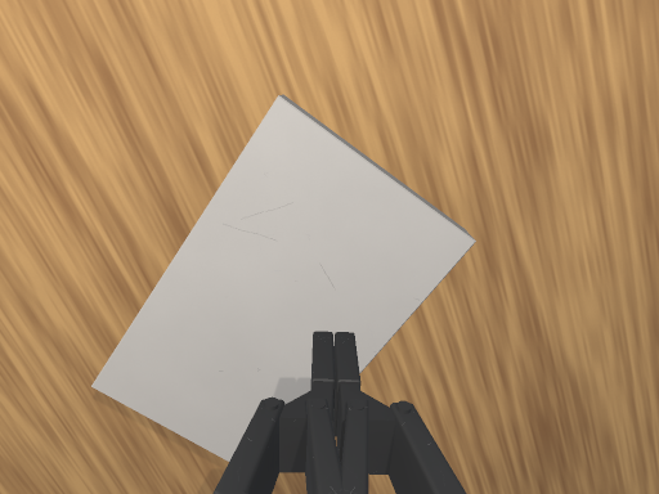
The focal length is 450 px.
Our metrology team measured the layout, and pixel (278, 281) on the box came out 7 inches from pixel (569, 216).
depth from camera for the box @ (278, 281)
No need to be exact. It's 10 inches away.
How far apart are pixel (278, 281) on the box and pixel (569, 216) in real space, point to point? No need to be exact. Straight line: 7 inches.
